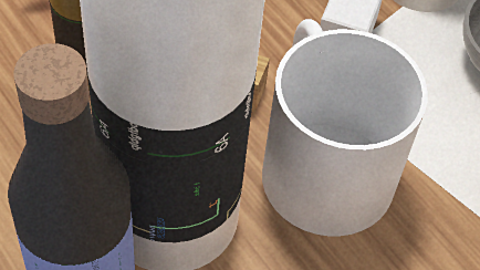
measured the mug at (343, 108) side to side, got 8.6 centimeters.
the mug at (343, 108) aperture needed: 8.6 centimeters.
